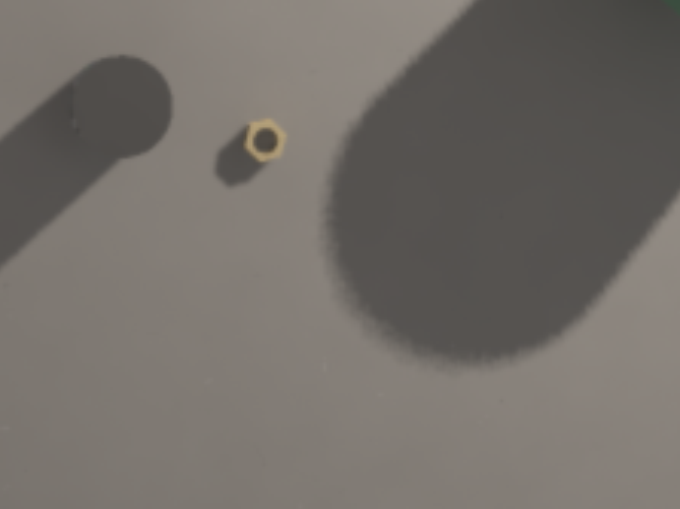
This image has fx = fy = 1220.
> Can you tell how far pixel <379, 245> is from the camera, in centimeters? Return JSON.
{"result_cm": 44.2}
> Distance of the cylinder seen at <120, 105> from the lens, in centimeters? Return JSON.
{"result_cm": 37.4}
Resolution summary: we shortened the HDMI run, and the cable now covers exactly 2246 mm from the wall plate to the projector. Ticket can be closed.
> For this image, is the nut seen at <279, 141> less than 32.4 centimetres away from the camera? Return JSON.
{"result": false}
